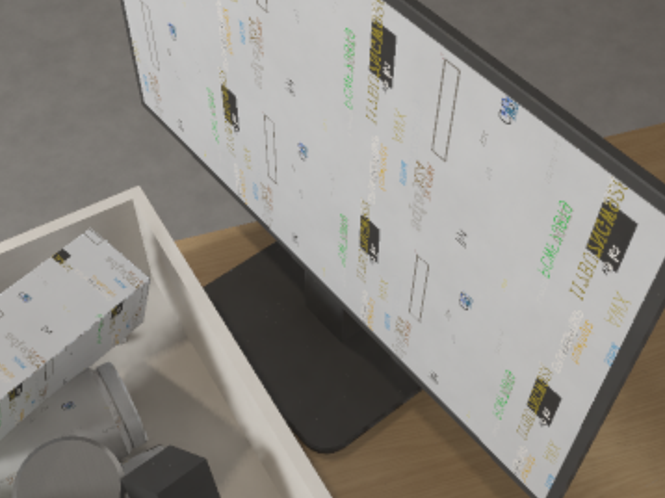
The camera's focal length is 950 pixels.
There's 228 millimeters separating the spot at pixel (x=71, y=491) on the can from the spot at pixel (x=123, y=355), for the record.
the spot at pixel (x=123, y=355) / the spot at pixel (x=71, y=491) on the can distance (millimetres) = 228
